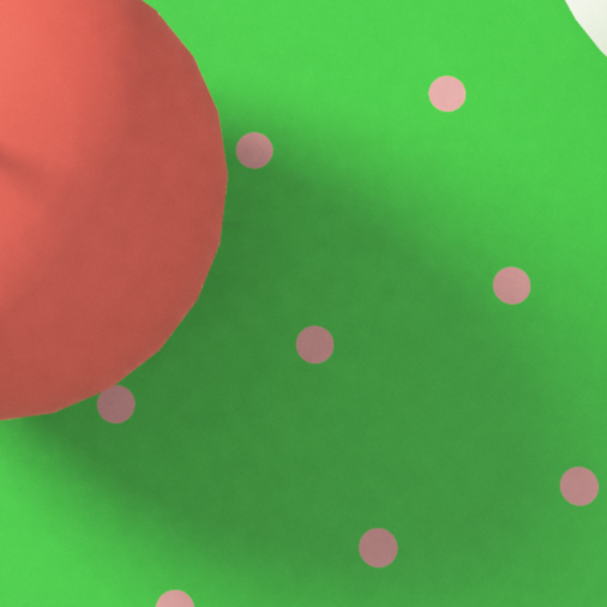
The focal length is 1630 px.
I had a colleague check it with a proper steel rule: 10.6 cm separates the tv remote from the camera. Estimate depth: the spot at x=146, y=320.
Maybe 22.9 cm.

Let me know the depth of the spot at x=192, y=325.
27.7 cm or so.

